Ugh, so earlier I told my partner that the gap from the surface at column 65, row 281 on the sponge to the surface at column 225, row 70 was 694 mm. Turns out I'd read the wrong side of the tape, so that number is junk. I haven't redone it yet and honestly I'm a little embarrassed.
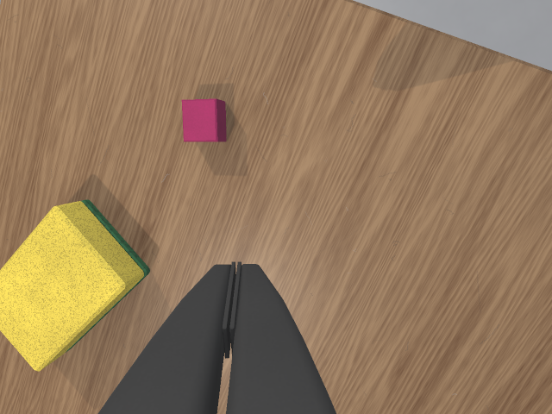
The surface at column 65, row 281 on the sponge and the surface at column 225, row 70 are 164 mm apart.
